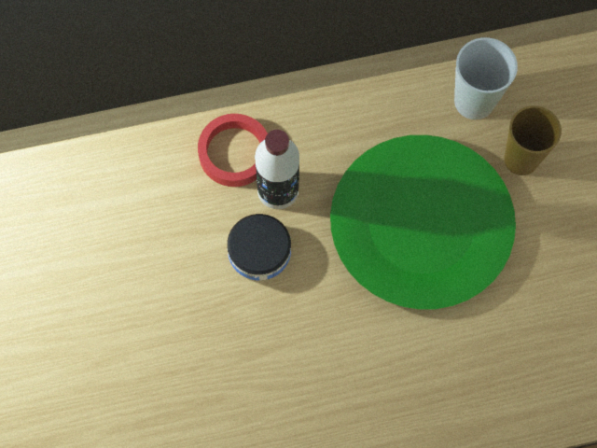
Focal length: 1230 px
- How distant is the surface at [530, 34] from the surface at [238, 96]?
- 0.61 meters
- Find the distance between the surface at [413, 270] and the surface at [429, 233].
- 0.06 meters
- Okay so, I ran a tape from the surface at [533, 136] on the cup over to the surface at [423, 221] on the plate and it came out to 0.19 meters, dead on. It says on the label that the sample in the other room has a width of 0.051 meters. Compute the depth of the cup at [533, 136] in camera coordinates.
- 1.68 meters
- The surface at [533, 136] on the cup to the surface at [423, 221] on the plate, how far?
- 0.19 meters
